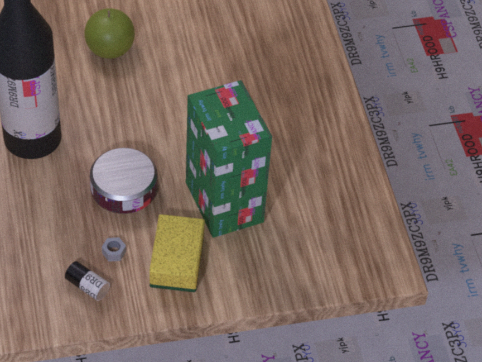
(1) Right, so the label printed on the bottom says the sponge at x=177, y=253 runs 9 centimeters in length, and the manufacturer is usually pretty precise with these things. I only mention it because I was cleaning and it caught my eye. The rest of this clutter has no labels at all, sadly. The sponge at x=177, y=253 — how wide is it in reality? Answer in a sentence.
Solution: The sponge at x=177, y=253 has a width of 6 centimeters.
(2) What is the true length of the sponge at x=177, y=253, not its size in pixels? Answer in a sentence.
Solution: The true length of the sponge at x=177, y=253, not its pixel size, is 9 centimeters.
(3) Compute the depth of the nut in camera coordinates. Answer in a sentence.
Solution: The nut has a depth from the camera of 167 centimeters.
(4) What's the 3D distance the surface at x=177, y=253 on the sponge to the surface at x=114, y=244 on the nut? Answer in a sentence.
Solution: Measured in 3D, the distance from the surface at x=177, y=253 on the sponge to the surface at x=114, y=244 on the nut is 9 centimeters.
